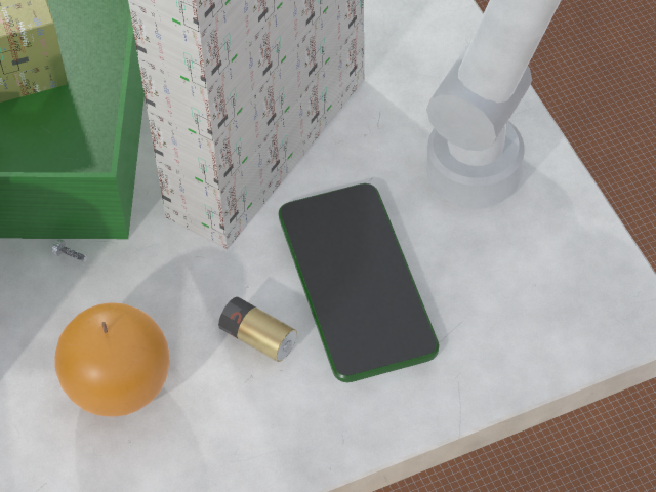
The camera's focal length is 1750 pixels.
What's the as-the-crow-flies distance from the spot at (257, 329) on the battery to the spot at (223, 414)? 6 cm
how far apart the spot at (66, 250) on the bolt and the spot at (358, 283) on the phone 22 cm
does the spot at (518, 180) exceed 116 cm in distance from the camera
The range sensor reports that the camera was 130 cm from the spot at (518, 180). yes
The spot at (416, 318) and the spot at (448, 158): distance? 13 cm
